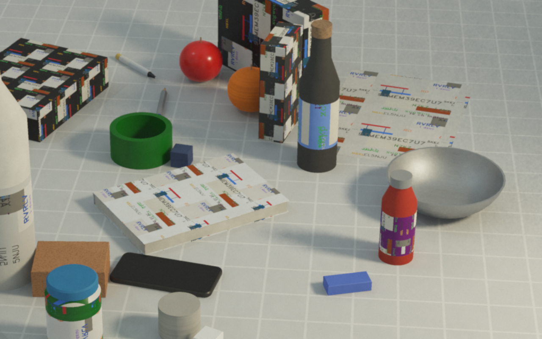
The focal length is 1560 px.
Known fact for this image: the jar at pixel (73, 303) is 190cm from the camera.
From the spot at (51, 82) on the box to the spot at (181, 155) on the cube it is 28cm.
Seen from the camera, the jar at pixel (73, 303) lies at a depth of 190cm.
